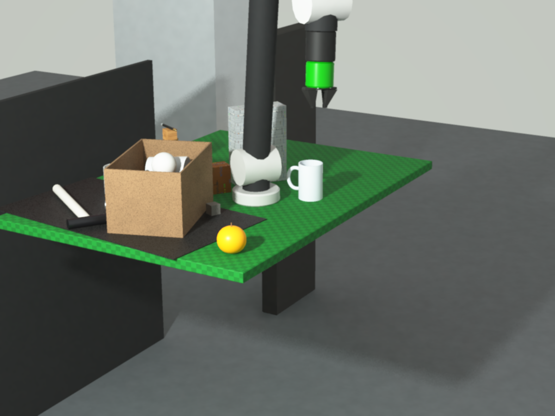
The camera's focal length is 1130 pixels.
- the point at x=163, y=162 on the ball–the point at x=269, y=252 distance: 1.3 feet.
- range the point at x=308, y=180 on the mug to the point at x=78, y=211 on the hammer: 2.1 feet.
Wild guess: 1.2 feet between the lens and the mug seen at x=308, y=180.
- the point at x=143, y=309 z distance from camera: 13.7 feet.
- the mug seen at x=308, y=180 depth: 10.2 feet.
